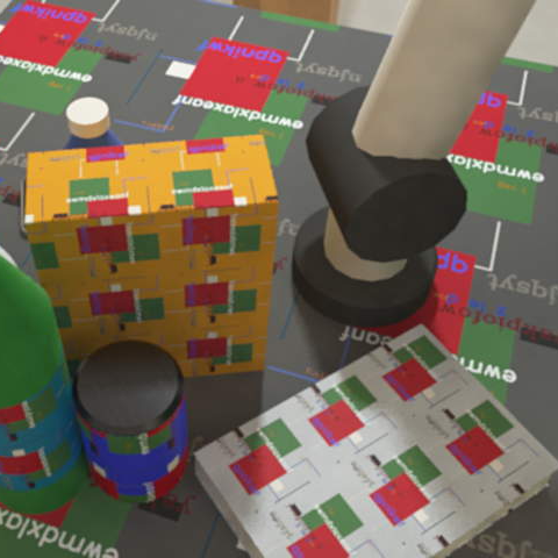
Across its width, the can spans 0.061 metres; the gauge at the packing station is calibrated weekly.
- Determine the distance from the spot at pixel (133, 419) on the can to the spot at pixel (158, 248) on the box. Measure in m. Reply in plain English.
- Measured in 3D, the distance from the spot at pixel (133, 419) on the can to the spot at pixel (158, 248) on the box is 0.098 metres.
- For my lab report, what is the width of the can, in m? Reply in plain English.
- In reality, the can is 0.061 metres wide.
